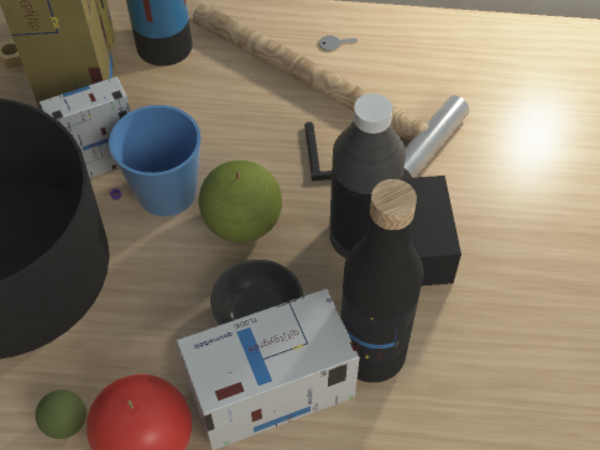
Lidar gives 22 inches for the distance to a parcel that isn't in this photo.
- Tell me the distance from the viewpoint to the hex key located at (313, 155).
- 35.6 inches
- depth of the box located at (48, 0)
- 31.8 inches
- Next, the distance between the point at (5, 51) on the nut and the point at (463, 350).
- 22.7 inches
